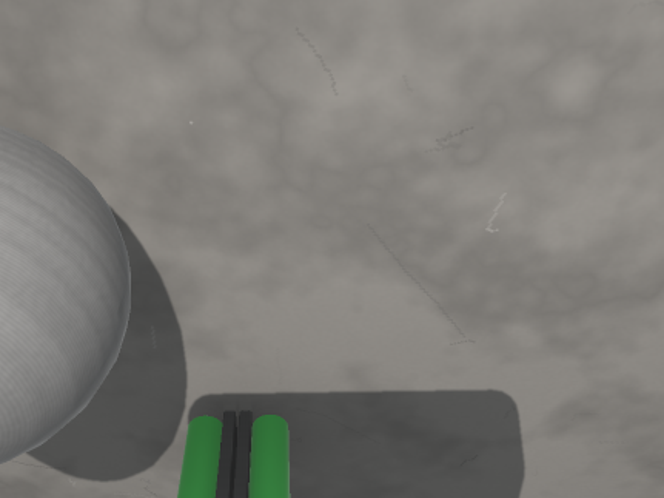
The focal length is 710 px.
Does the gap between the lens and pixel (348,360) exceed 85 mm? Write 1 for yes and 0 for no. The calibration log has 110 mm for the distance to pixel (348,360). 1
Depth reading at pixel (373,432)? 123 mm
